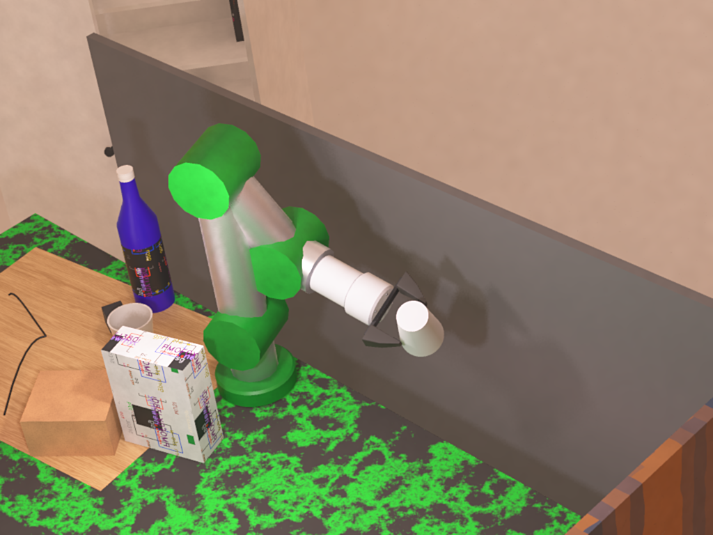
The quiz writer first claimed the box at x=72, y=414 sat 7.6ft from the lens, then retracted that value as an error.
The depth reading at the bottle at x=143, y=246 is 10ft.
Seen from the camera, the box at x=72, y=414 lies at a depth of 9.2ft.
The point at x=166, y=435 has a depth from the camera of 9.1ft.
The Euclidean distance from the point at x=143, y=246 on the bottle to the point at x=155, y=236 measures 0.1ft.
